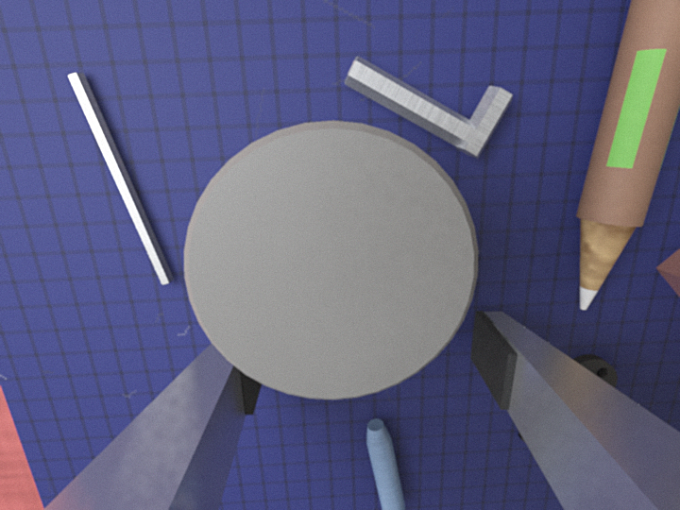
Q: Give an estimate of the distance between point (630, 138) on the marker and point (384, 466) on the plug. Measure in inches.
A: 4.8
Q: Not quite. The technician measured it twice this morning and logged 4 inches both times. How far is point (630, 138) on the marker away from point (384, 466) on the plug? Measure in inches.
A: 4
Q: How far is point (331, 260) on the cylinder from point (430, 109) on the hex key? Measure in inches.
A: 2
